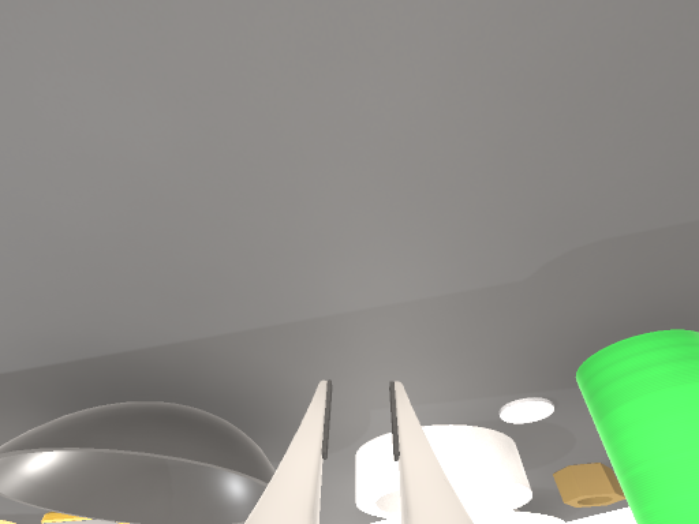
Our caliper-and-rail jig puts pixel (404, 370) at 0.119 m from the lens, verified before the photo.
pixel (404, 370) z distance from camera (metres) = 0.119
